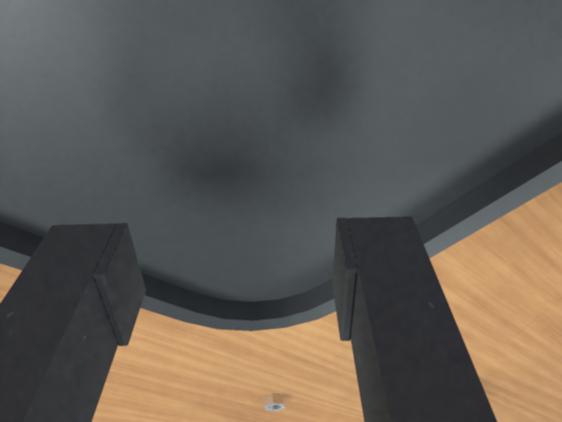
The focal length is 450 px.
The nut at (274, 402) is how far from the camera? The nut at (274, 402) sits about 225 mm away.
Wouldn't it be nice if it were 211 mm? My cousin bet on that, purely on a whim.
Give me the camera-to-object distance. Depth: 225 mm.
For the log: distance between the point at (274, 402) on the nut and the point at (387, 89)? ~179 mm
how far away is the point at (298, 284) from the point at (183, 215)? Approximately 49 mm.
